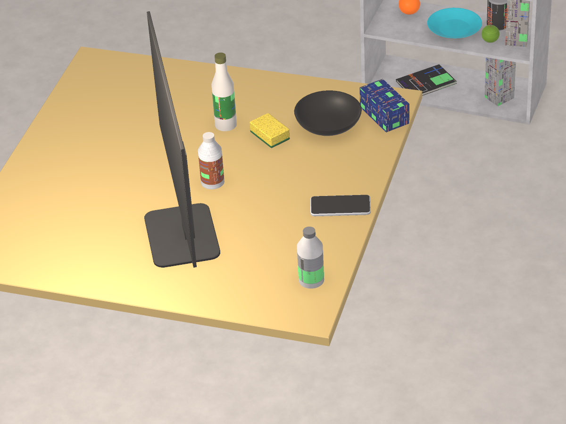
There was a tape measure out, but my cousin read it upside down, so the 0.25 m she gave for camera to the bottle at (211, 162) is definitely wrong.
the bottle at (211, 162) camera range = 4.54 m
